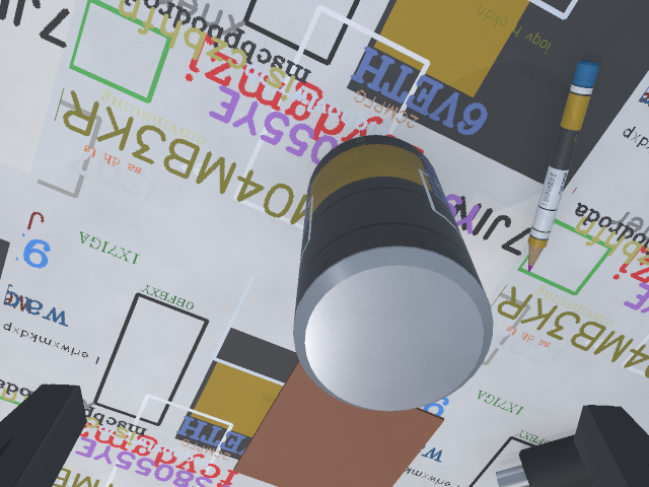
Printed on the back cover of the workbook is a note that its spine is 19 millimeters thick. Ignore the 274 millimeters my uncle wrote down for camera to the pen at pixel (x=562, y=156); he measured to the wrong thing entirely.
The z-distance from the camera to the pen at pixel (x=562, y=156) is 285 millimeters.
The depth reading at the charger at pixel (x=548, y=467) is 360 millimeters.
